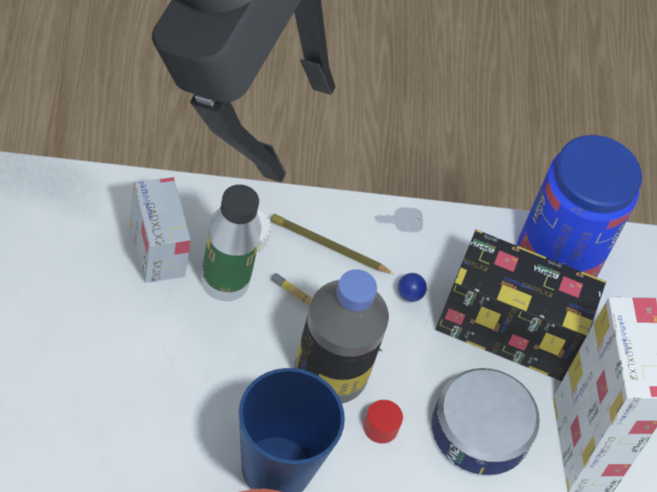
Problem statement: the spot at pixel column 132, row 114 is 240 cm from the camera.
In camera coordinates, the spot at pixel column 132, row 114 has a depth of 240 cm.
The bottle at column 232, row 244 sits 139 cm from the camera.
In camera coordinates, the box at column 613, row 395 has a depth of 130 cm.
